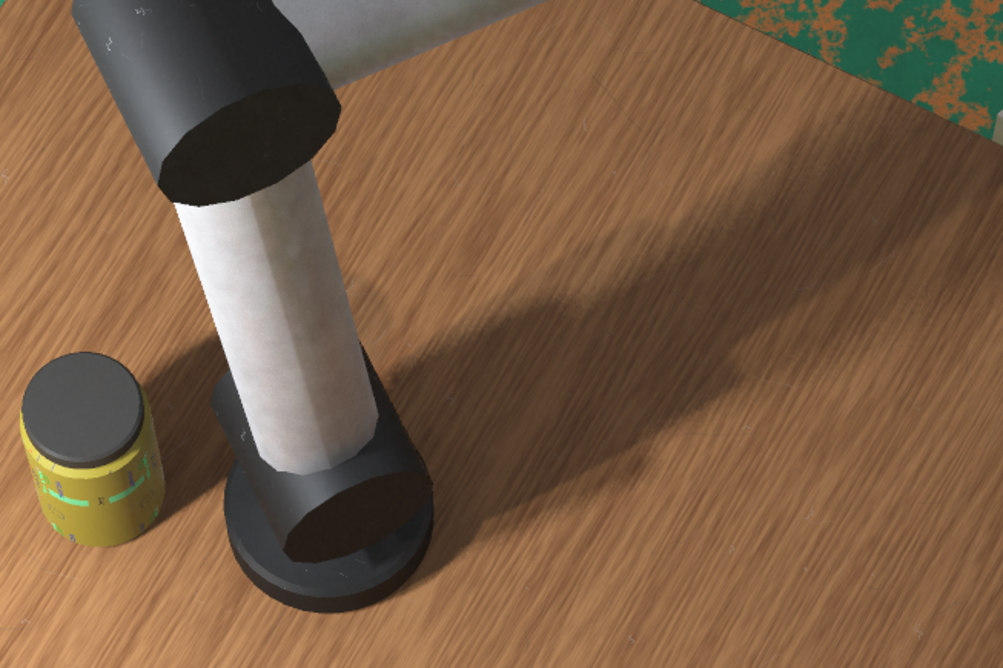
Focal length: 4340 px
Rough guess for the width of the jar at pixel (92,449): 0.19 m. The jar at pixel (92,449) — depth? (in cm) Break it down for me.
Real size ≈ 7.8 cm
Endpoints: (30, 462), (155, 436)
Size in pixels = sqrt((155 - 30)^2 + (462 - 436)^2) = 128 px
Distance from the camera = focal length * real size / size in pixels = 4340 * 7.8 / 128 = 264.5 cm
